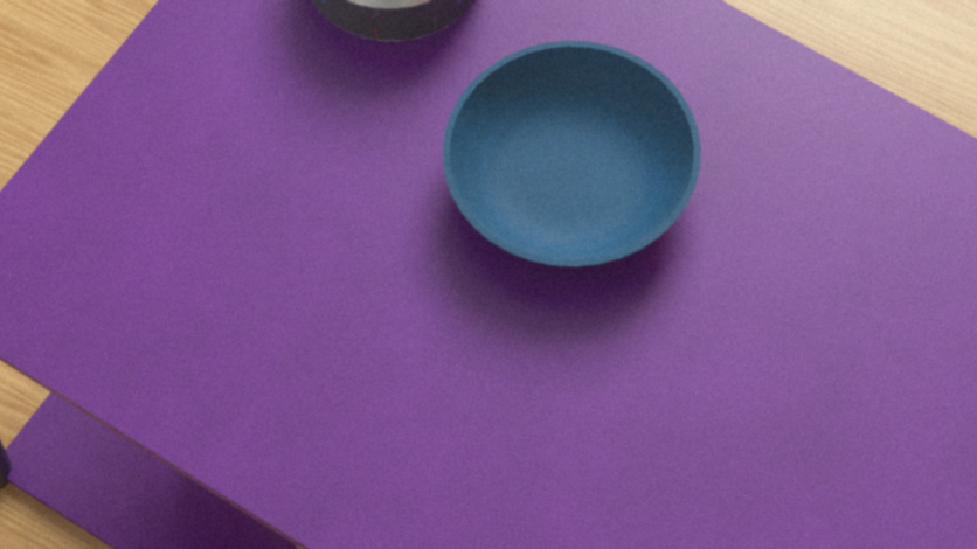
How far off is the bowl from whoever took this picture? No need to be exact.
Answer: 118cm
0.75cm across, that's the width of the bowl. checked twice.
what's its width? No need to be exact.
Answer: About 11cm, going by the photo. Is 0.75cm a typo?
